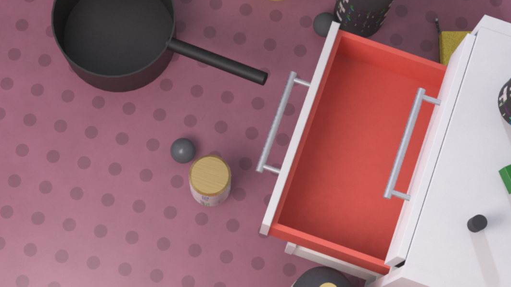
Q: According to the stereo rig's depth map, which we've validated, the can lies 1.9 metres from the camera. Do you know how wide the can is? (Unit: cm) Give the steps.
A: Depth ≈ 190.0 cm (given)
Opposite edges: (189, 180), (230, 180)
Span in the image = 230 - 189 = 41 px
Focal length ≈ 1150 px
True span = depth × span in the image / focal length = 190.0 × 41 / 1150 = 6.8 cm
